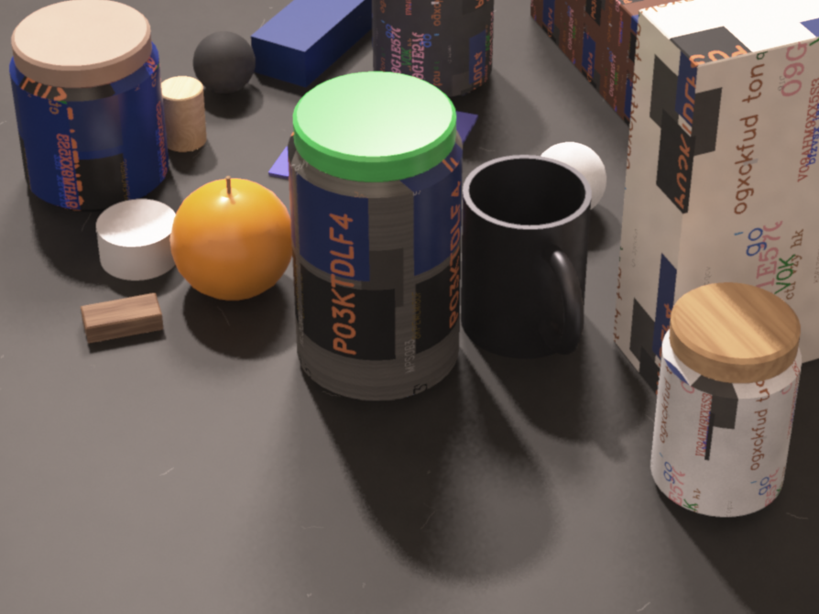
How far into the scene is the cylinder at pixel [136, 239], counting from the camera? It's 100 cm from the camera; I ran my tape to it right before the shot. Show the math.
Depth ~ 100.0 cm (from the question)
No estimate is needed, so the answer is 100.0 cm.
